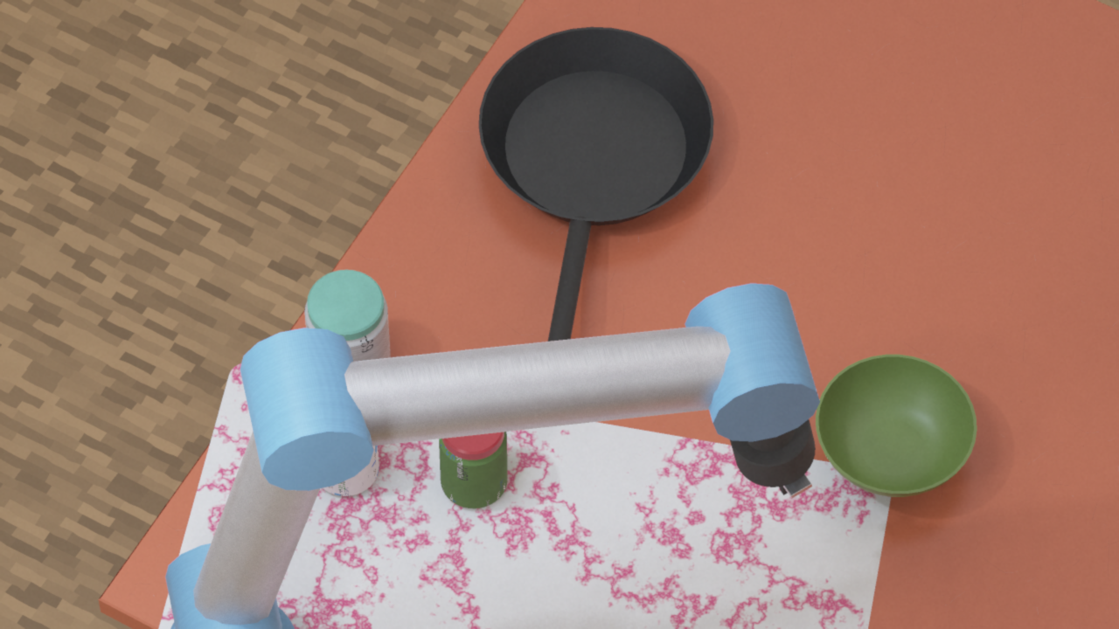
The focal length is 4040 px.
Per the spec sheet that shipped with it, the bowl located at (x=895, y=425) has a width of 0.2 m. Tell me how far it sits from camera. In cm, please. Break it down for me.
Real size = 20.0 cm (given)
Endpoints: (841, 370), (949, 478)
Size in pixels = sqrt((949 - 841)^2 + (478 - 370)^2) = 153 px
Distance from the camera = focal length * real size / size in pixels = 4040 * 20.0 / 153 = 528.1 cm
